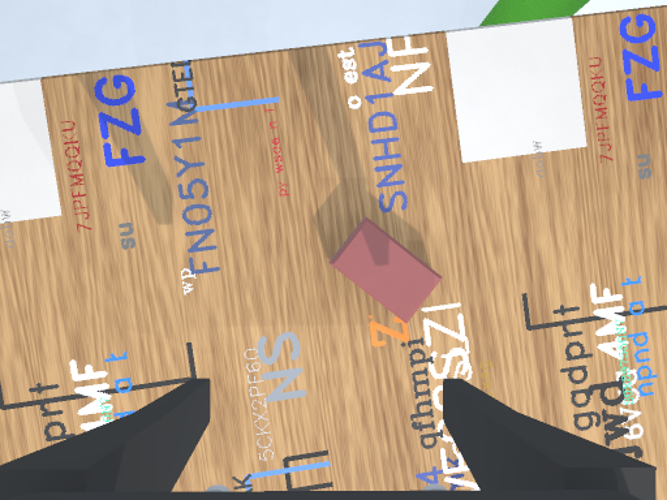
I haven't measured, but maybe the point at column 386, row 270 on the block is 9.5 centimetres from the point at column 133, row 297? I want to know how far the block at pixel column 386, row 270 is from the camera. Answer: ~16.8 centimetres
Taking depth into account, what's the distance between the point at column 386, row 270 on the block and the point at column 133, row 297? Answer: ~11.3 centimetres
